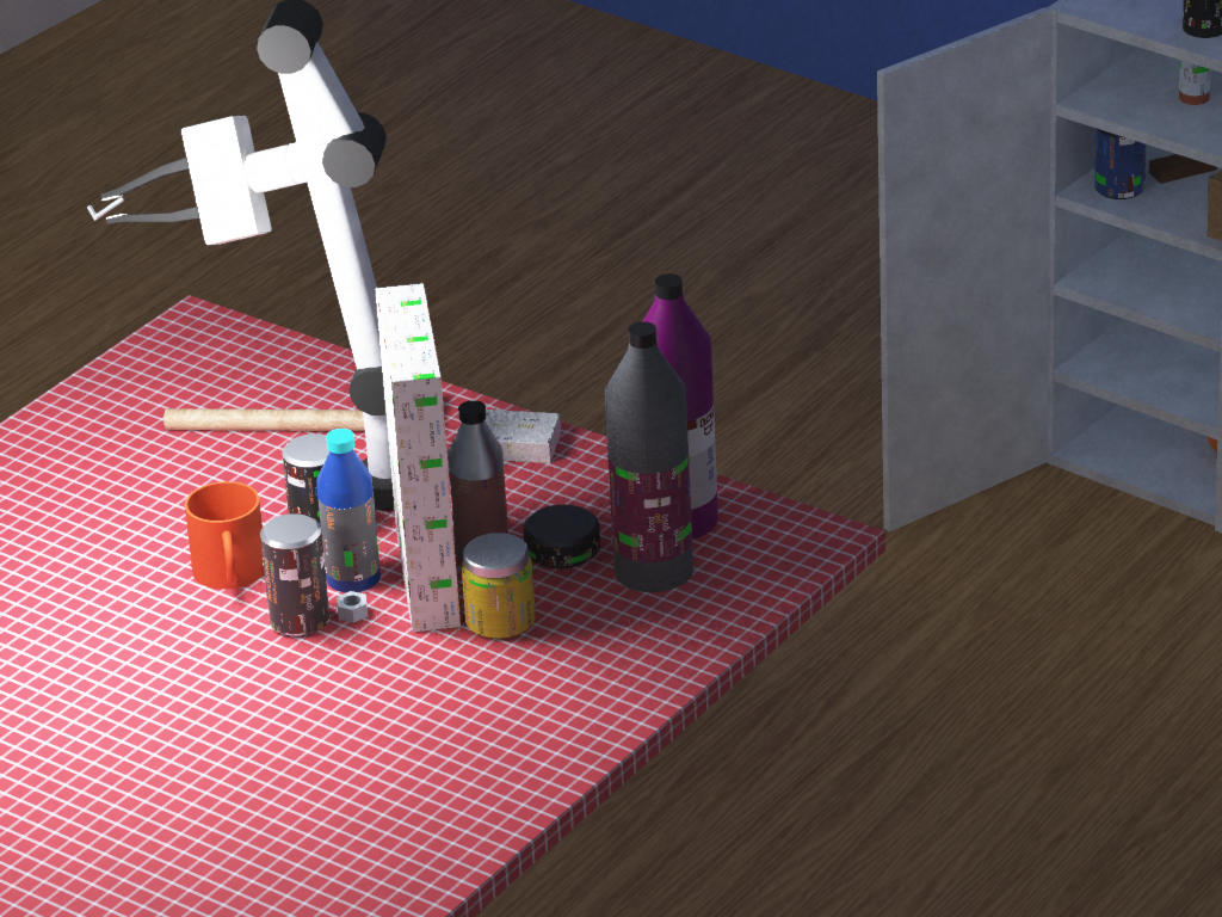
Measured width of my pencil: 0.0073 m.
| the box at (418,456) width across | 0.06 m |
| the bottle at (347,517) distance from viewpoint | 4.77 m |
